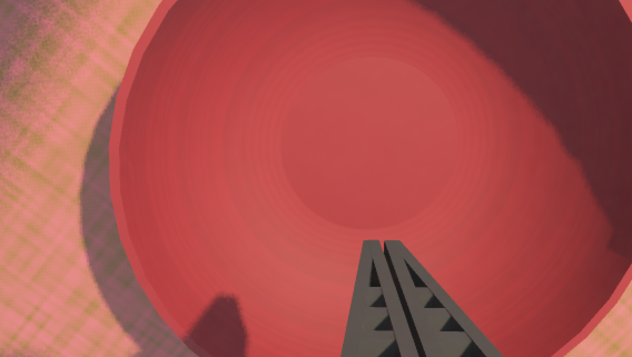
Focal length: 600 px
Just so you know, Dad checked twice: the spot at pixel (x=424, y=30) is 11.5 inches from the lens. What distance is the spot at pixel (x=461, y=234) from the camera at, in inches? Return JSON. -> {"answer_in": 12.6}
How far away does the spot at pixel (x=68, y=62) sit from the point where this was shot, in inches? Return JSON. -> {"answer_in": 11.7}
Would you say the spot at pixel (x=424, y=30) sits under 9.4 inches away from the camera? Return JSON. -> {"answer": false}
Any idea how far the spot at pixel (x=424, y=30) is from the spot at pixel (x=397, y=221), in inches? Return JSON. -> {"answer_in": 4}
